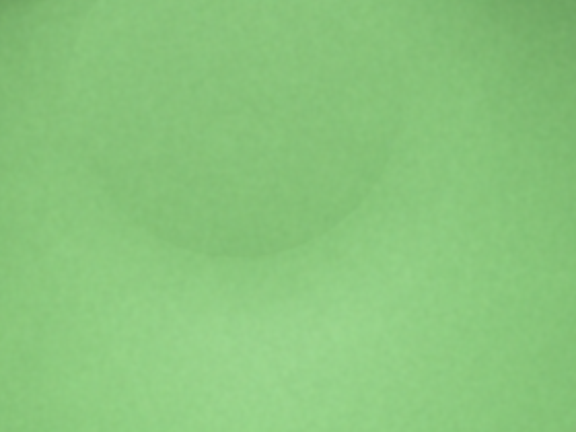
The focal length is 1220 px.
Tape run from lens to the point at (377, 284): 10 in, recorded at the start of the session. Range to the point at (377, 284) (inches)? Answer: 10 in
